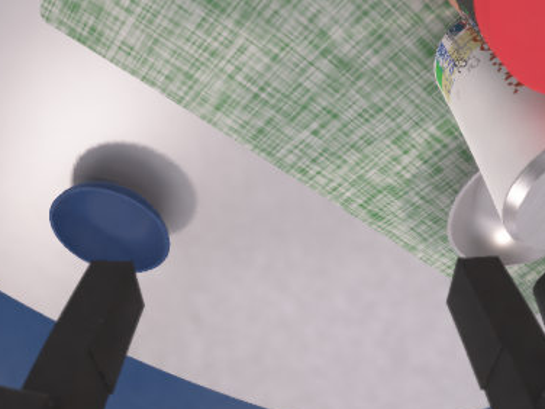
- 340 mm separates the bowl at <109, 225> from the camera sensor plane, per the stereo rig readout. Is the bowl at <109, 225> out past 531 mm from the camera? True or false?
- False
